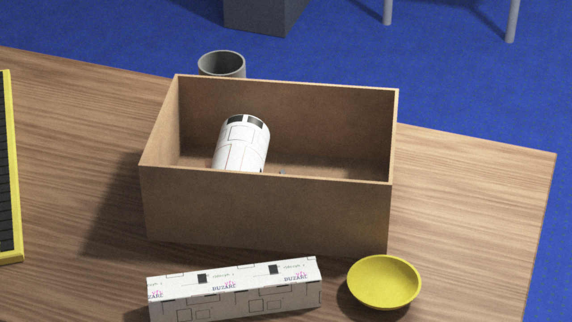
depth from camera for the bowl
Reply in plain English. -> It's about 1.138 m away.
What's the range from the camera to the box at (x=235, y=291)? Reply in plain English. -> Roughly 1.072 m from the viewpoint.
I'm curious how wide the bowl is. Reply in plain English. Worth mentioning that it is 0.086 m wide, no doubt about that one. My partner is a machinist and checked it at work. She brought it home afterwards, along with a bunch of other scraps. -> 0.086 m wide.
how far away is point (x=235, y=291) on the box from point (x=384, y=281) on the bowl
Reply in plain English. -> 0.186 m
